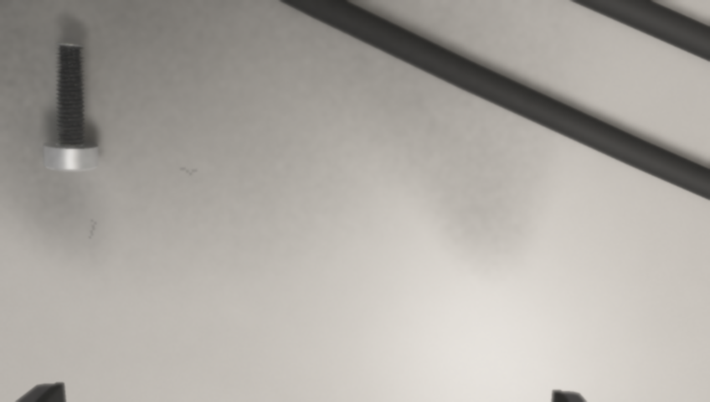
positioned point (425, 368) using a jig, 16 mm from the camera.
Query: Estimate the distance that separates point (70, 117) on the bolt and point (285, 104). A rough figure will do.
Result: 5 cm
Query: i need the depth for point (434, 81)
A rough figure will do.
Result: 14 cm
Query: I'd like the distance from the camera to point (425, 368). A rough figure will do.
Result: Roughly 16 cm. The 16 mm figure must have the wrong number or unit.
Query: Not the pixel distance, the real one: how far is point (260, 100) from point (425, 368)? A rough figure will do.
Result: 8 cm
